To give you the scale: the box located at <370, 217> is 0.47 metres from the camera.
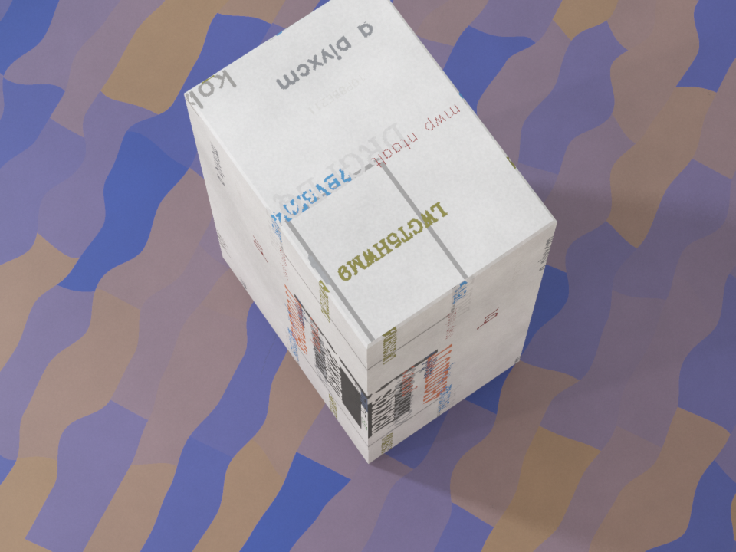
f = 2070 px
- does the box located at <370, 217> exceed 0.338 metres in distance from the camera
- Yes
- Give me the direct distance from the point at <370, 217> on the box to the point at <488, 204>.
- Approx. 0.027 metres
